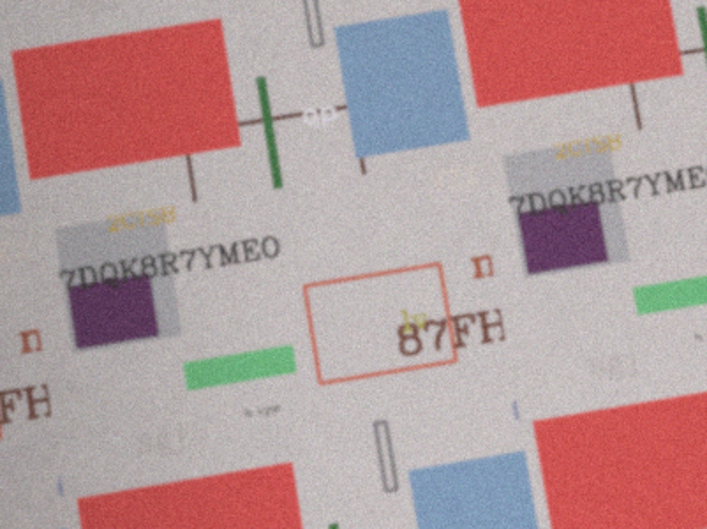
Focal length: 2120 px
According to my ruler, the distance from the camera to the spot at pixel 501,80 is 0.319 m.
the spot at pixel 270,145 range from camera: 0.318 m.
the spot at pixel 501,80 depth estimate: 0.319 m.
